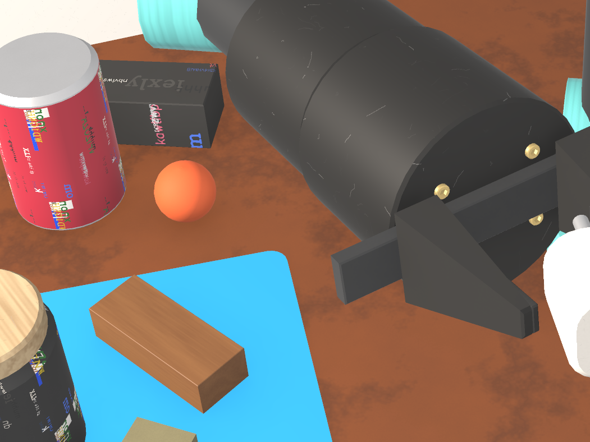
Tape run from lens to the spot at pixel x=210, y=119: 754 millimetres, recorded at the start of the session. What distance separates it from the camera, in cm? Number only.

75.4

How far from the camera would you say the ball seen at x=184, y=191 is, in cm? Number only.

69.8

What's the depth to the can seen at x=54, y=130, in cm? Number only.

67.6

